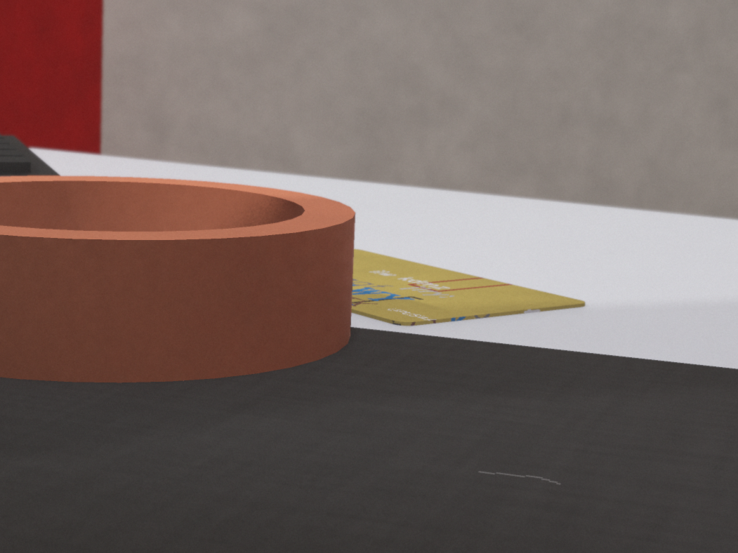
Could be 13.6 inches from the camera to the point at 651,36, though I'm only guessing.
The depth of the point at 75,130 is 91 inches.
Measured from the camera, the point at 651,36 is 95.8 inches away.
